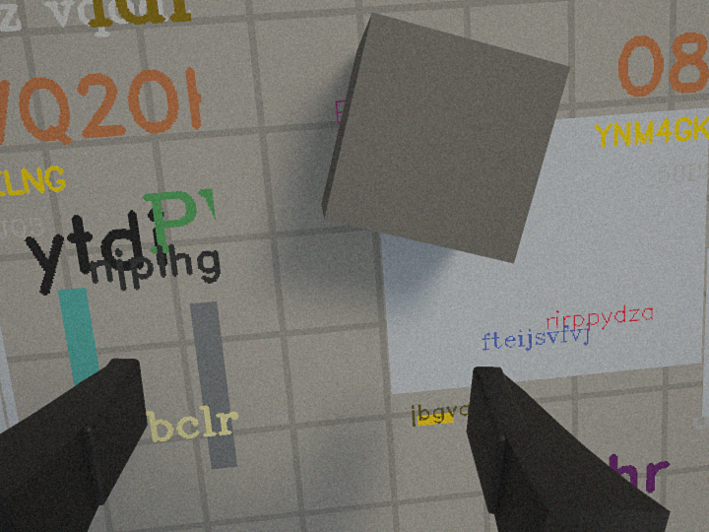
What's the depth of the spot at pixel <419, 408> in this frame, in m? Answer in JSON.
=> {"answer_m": 0.194}
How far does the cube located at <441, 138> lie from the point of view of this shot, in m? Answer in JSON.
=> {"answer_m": 0.133}
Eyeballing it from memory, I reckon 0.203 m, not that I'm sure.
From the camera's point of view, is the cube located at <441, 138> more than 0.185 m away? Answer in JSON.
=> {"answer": false}
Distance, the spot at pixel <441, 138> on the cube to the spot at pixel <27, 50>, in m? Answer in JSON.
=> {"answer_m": 0.122}
